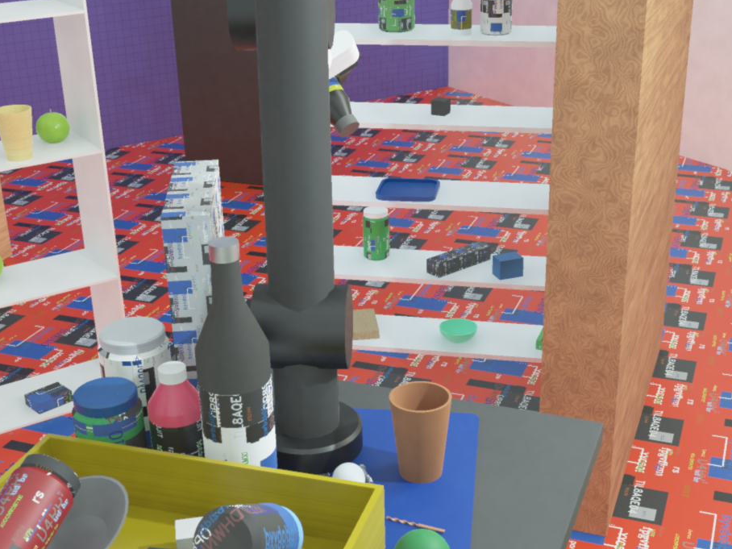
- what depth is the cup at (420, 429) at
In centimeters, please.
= 116.3
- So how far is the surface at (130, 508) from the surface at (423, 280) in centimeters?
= 164.5
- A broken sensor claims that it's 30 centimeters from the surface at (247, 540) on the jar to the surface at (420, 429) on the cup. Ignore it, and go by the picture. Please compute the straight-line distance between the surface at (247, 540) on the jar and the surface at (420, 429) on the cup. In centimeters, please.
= 28.8
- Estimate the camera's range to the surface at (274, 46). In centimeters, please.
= 108.5
